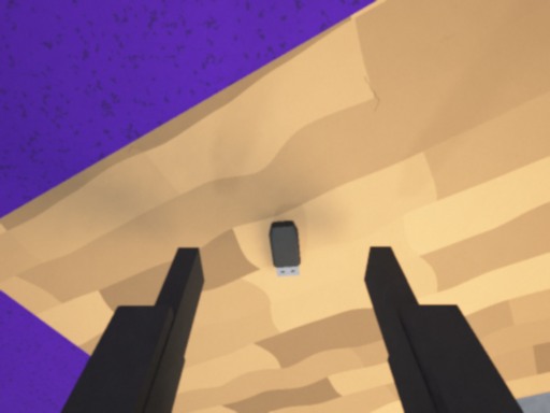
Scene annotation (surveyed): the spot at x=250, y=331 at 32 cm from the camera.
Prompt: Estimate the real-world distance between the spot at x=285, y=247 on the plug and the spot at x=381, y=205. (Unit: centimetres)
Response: ~8 cm

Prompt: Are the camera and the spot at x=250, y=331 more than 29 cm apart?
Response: yes

